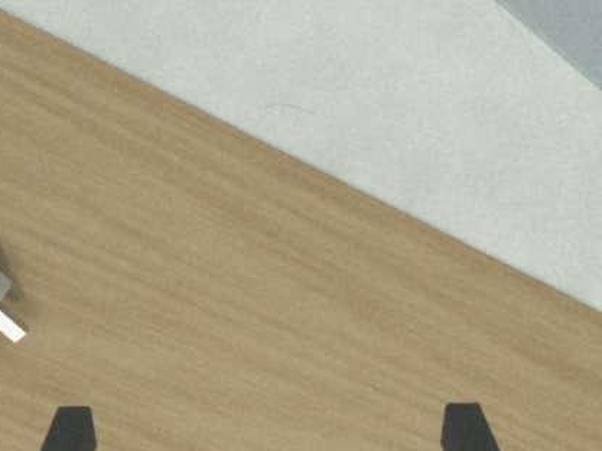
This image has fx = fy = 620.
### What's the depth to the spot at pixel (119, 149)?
20.6cm

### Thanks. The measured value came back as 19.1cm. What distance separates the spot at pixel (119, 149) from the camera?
19.1cm

